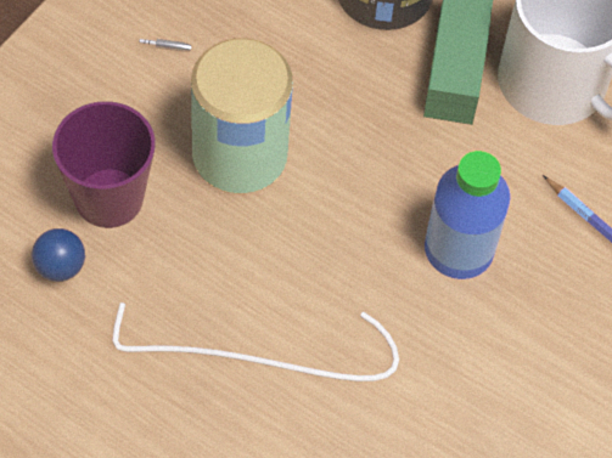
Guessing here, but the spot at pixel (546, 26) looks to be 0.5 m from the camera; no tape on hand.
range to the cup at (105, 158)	1.34 m
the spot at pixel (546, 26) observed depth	1.42 m
